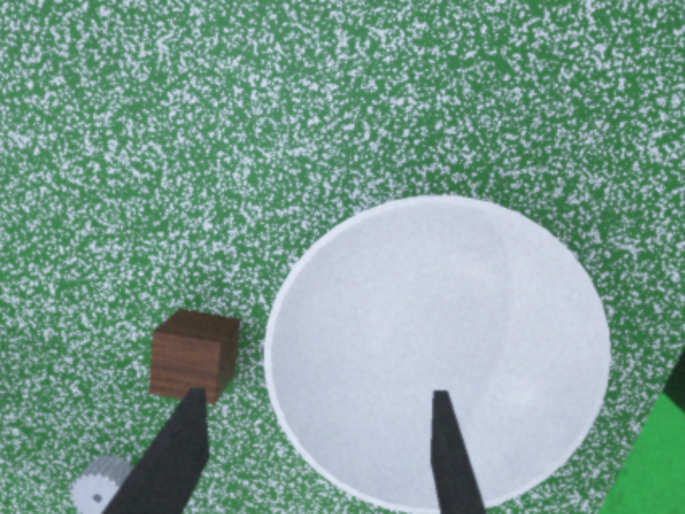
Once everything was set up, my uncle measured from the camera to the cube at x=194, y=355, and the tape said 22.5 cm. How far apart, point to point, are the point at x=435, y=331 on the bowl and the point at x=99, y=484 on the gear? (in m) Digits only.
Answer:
0.183
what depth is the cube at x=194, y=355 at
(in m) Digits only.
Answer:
0.225
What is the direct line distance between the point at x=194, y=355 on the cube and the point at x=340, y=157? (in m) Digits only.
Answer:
0.107
